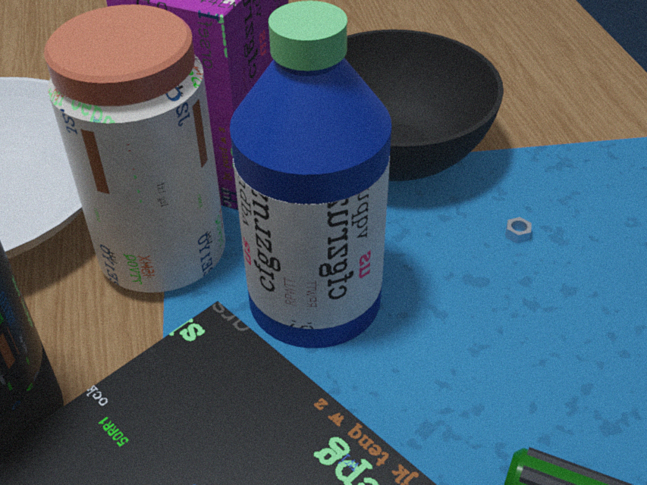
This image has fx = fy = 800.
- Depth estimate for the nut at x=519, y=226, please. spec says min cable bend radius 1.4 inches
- 18 inches.
